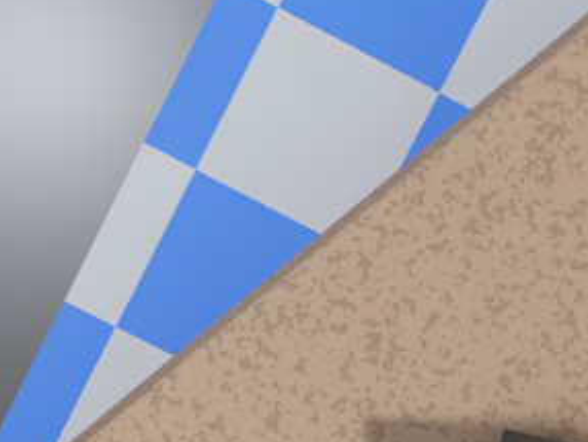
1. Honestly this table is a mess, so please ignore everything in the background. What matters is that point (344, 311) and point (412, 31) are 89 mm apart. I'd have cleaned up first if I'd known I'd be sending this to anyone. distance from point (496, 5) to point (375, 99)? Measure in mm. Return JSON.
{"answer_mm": 46}
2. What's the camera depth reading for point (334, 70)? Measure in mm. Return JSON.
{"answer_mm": 295}
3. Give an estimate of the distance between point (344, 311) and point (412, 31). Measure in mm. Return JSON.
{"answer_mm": 89}
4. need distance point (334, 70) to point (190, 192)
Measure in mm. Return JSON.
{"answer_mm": 57}
